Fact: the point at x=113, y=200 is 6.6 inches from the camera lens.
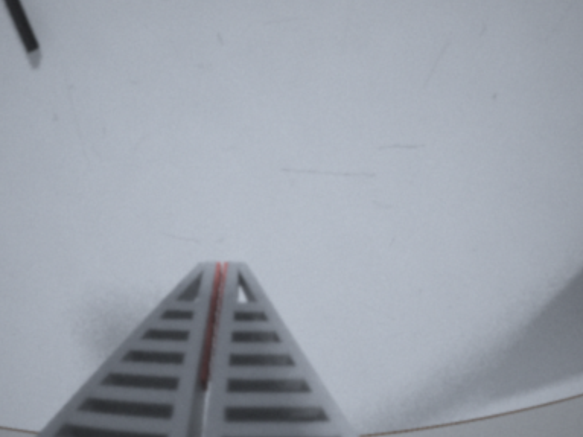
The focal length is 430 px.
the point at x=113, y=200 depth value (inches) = 6.6
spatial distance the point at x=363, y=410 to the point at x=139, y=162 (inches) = 12.9
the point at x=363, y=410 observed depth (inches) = 14.9
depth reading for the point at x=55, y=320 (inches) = 9.3
